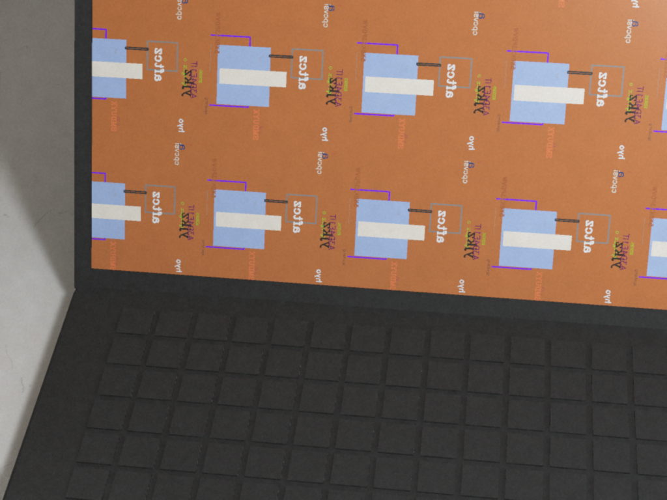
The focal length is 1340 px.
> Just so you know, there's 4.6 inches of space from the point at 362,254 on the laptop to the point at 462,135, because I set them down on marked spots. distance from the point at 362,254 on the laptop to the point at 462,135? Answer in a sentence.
That's given as 4.6 inches.
